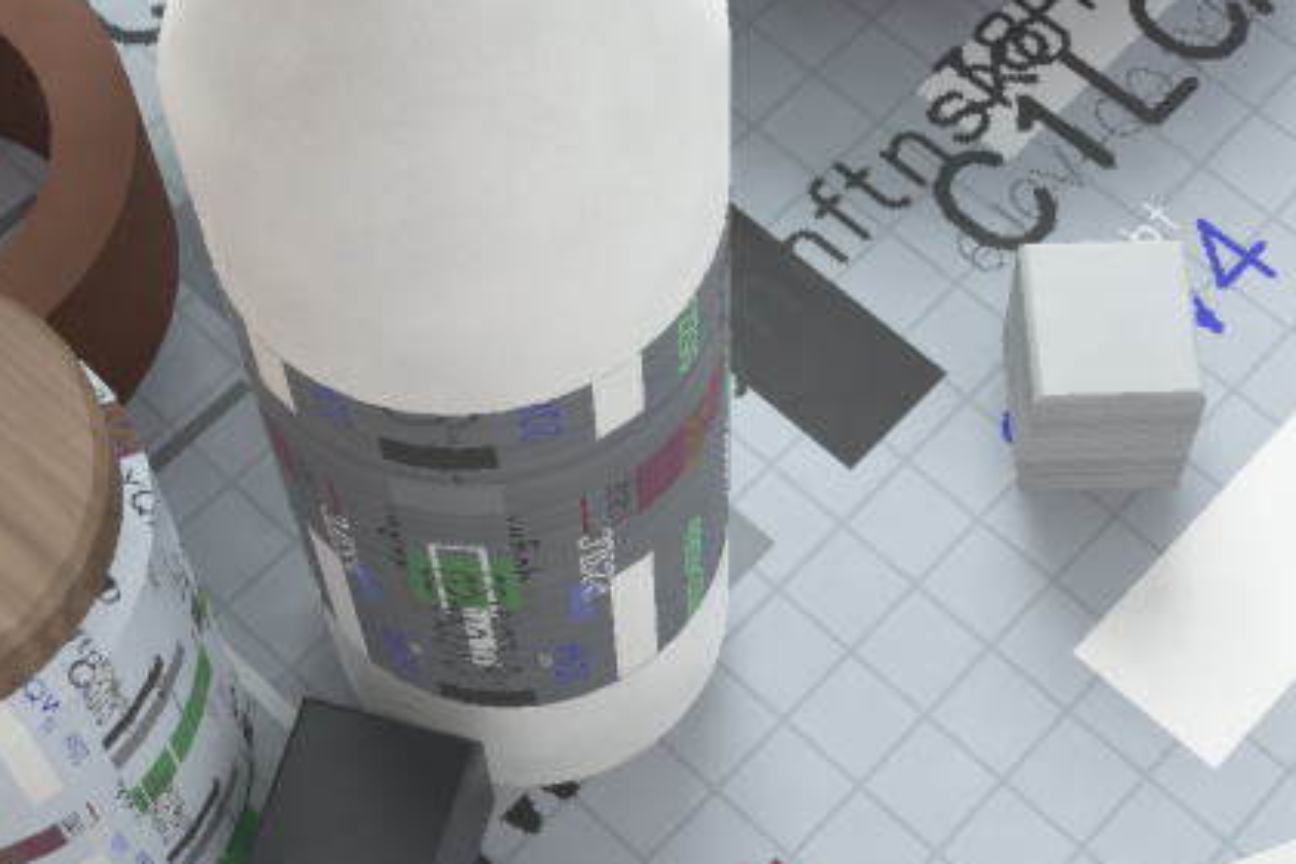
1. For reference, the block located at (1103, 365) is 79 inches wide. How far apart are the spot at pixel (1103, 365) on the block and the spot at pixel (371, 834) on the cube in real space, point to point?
~6.2 inches
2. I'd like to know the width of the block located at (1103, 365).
I think there's been a mix-up: it looks like 1.5 inches, not 79 inches.
